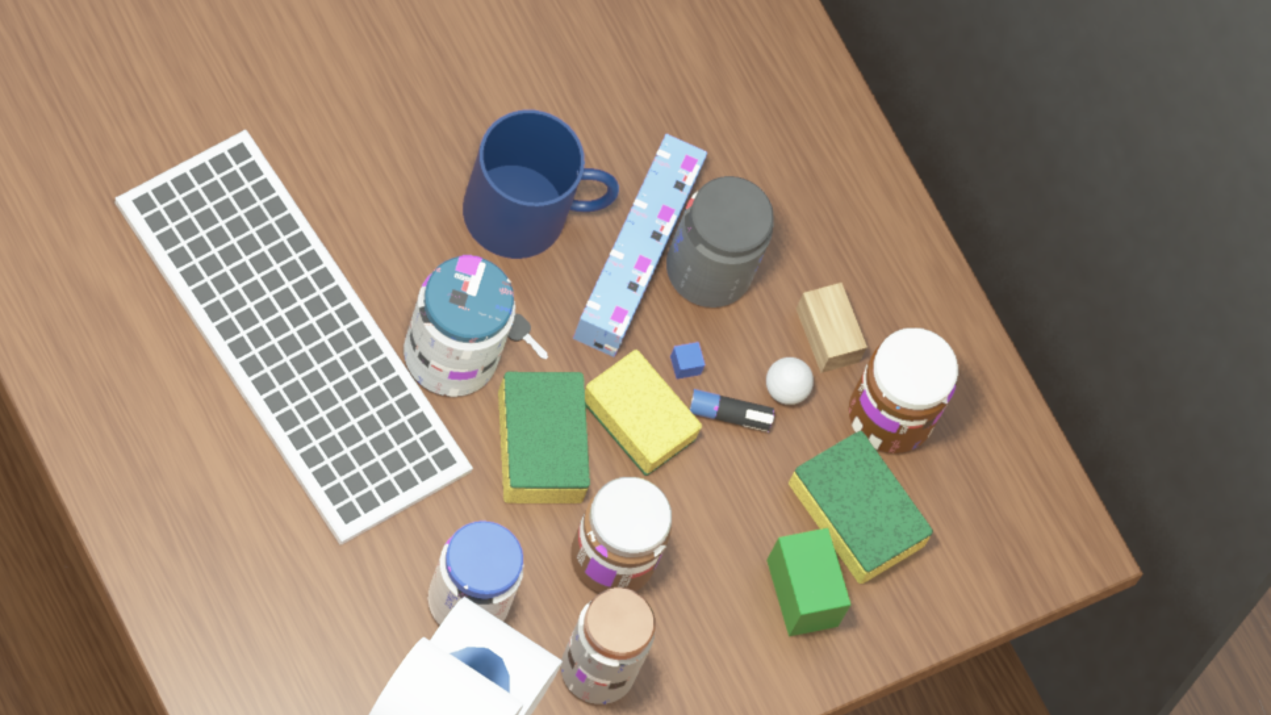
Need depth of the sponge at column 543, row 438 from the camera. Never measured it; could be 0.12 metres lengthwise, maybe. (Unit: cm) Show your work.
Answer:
Actual size ≈ 11.1 cm
Opposite edges: (540, 372), (547, 502)
Size in the image = √((547 − 540)² + (502 − 372)²) = 130 px
Focal length ≈ 5130 px
Depth = focal length × actual size ÷ size in the image = 5130 × 11.1 ÷ 130 = 438.0 cm
